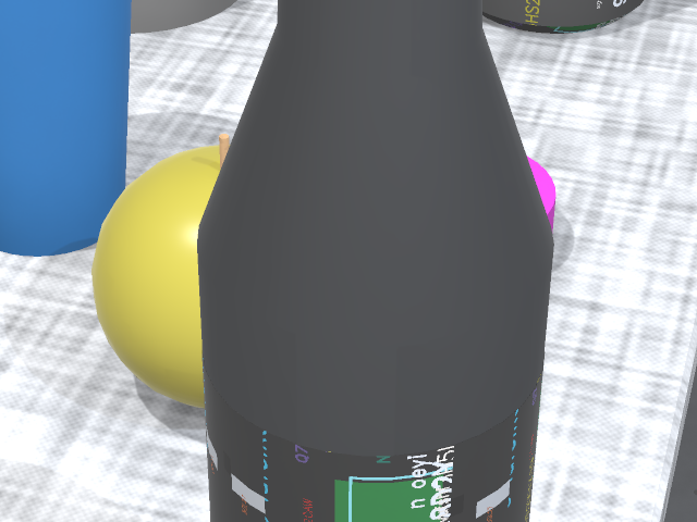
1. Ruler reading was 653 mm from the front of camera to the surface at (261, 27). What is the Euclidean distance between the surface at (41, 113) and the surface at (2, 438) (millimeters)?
96 mm
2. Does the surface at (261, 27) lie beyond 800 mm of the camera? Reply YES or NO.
NO
